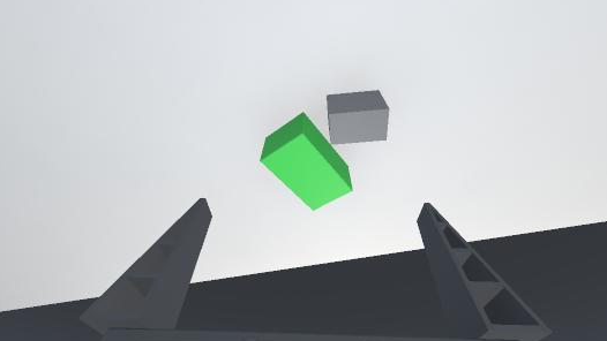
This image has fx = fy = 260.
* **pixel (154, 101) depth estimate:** 6.2 inches.
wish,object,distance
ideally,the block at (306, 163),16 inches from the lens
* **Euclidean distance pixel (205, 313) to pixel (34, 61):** 81.9 inches.
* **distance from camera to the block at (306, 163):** 5.9 inches.
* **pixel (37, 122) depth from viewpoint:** 6.6 inches.
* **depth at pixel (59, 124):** 6.7 inches.
